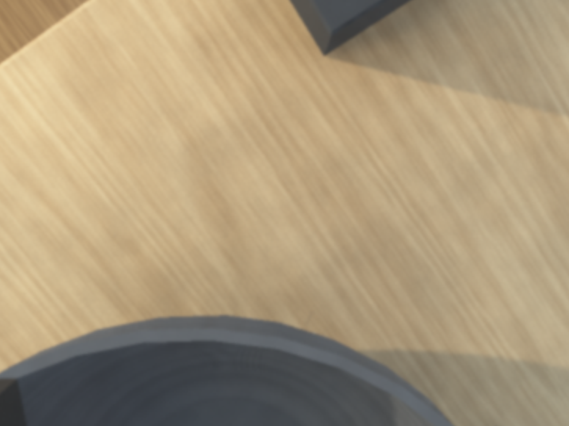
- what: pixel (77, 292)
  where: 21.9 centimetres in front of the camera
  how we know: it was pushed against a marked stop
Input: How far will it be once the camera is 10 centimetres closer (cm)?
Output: Going by the figure you gave, it's 11.9 centimetres.
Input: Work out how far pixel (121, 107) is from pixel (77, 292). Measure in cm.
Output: The direct distance between pixel (121, 107) and pixel (77, 292) works out to 6.9 centimetres.
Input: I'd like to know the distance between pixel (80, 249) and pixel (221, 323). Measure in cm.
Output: A straight line from pixel (80, 249) to pixel (221, 323) would be 9.3 centimetres long.
